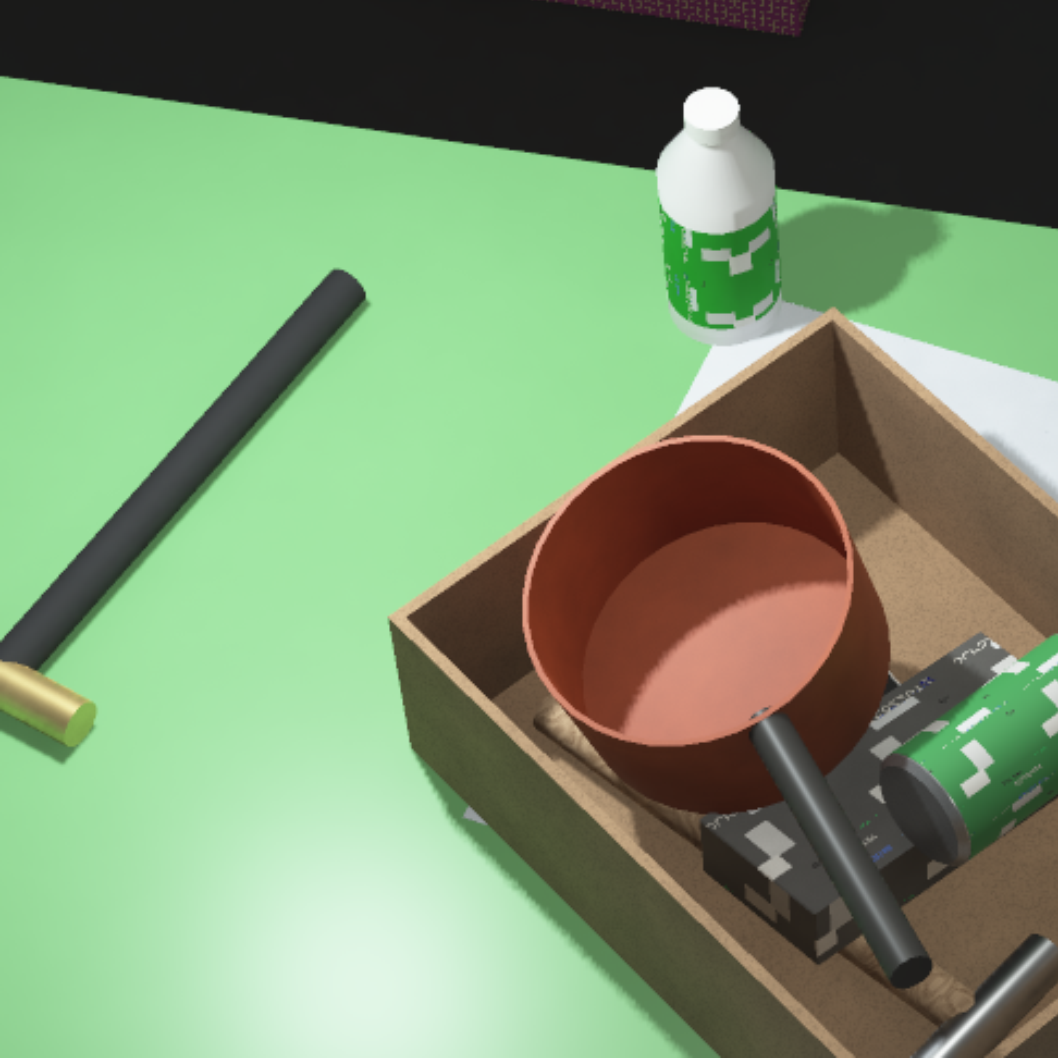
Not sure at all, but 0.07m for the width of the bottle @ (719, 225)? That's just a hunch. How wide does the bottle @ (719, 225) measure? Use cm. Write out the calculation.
Distance ≈ 263.4 cm
Edge pixels: (660, 220), (775, 213)
Size in the image = √((775 − 660)² + (220 − 213)²) = 115 px
Focal length ≈ 4810 px
Actual size = distance × size in the image / focal length = 263.4 × 115 / 4810 = 6.3 cm
